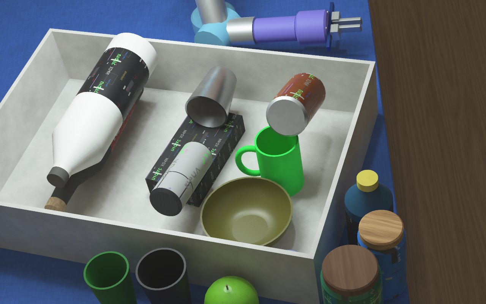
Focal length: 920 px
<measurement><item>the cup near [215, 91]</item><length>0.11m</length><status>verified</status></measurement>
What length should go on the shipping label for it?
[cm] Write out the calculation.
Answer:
Real span = 11.0 cm (your figure)
No estimate is needed, so the answer is 11.0 cm.
